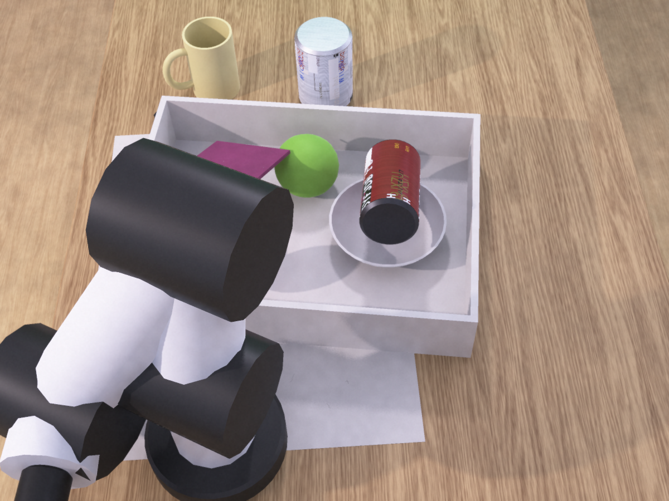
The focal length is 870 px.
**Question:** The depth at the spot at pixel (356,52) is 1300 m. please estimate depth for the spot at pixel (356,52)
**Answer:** I think there's been a mix-up: it looks like 1257 mm, not 1300 m.

